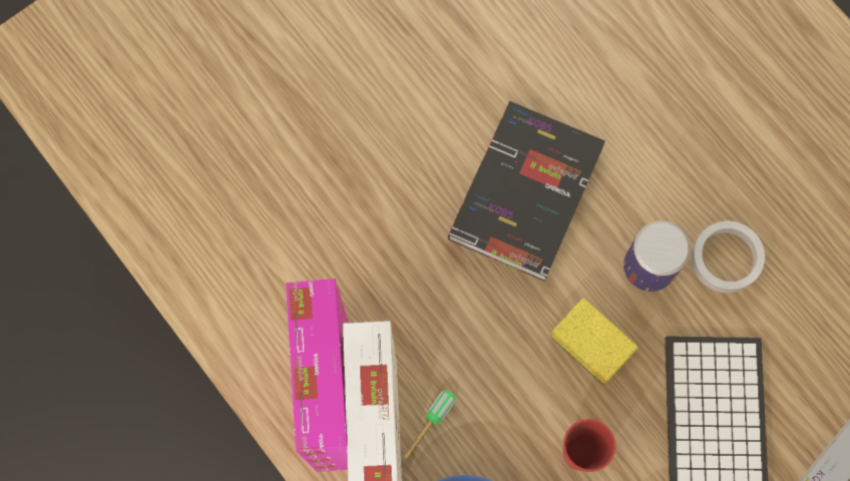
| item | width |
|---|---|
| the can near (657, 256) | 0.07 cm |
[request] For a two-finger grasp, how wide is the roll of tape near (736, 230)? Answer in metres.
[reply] ~0.1 metres
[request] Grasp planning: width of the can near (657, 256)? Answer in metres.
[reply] Roughly 0.07 metres. The 0.07 cm figure must have the wrong number or unit.
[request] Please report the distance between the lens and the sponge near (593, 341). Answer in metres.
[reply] ~1.8 metres
